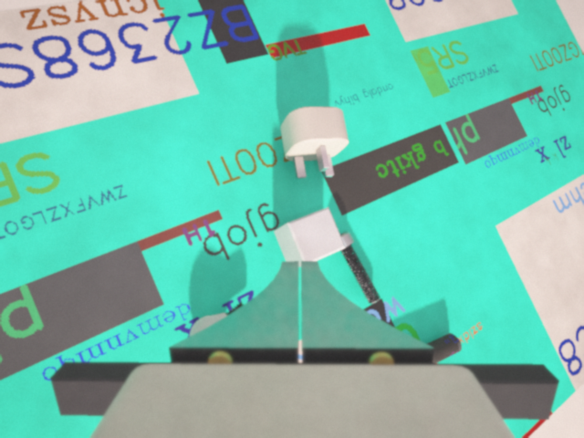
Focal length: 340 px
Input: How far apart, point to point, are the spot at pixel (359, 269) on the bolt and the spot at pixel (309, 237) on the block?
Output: Approximately 0.054 m.
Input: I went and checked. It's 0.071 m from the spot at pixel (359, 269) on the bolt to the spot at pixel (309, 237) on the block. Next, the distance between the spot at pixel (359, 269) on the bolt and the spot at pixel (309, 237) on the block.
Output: 0.071 m.
